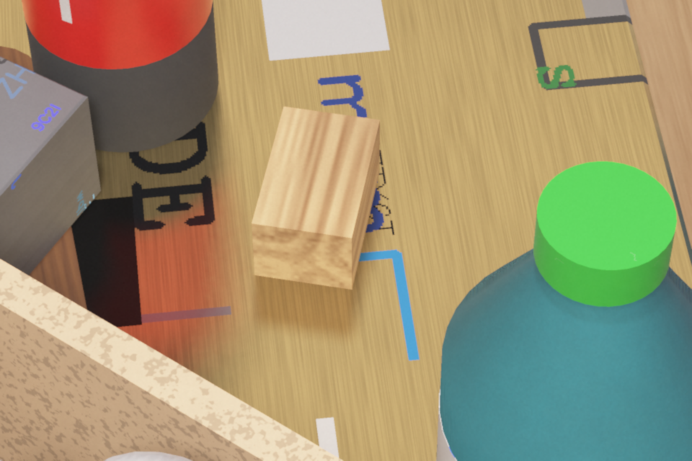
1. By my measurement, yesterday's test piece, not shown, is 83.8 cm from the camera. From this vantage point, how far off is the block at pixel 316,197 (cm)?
around 70.4 cm
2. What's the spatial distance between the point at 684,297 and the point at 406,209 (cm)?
around 21.8 cm
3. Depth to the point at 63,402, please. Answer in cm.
around 58 cm
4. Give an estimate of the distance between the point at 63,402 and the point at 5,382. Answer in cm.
around 2.2 cm
